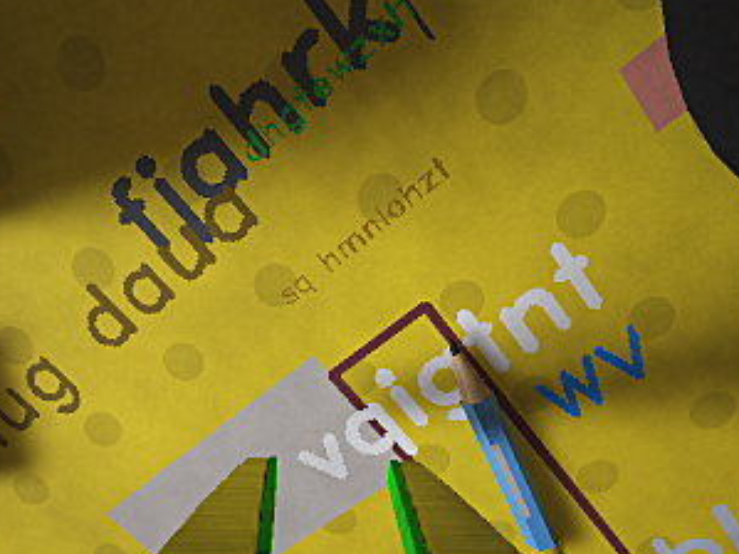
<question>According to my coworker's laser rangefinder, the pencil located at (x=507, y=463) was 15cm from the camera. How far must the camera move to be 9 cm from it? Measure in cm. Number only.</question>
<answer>6</answer>
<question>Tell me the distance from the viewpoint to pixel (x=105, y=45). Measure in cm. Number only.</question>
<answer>12.2</answer>
